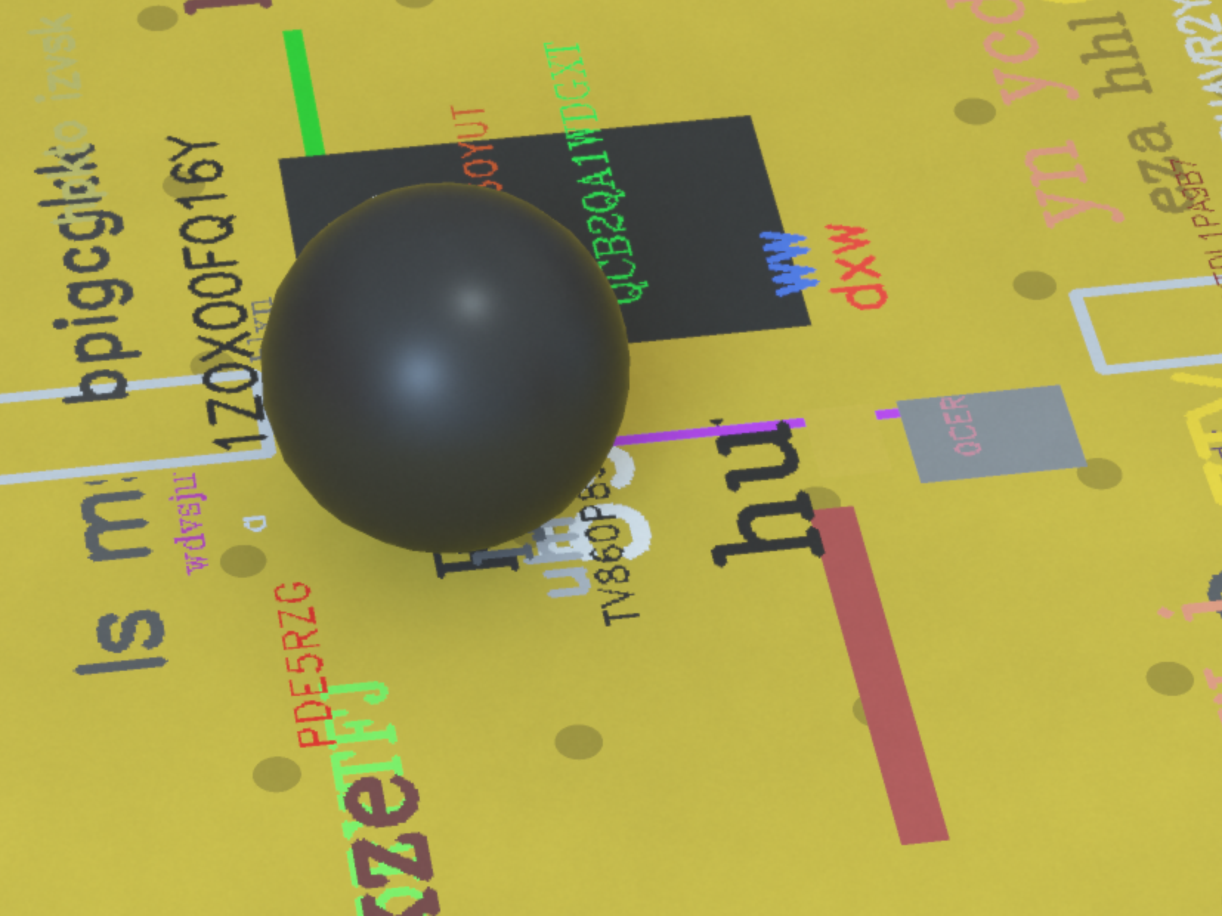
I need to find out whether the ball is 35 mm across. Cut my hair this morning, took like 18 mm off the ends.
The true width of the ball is 42 mm.
